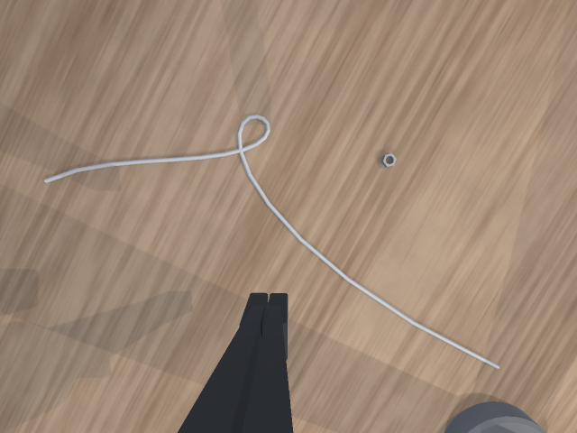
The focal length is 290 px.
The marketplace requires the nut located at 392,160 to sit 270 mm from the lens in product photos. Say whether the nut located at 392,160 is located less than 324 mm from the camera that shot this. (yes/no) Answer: Yes.
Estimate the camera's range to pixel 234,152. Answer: 230 mm.
